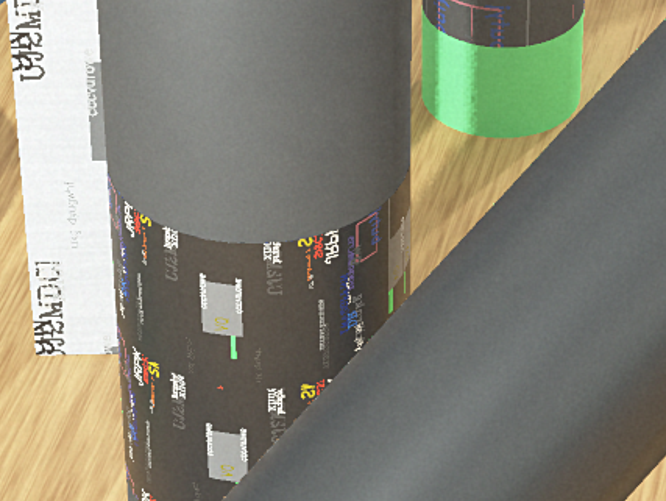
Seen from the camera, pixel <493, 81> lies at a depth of 48 inches.
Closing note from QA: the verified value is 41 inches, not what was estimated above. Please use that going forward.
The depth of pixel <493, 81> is 41 inches.
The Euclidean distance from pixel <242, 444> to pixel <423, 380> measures 9 inches.
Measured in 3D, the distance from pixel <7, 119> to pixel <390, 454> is 19 inches.
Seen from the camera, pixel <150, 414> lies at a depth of 33 inches.
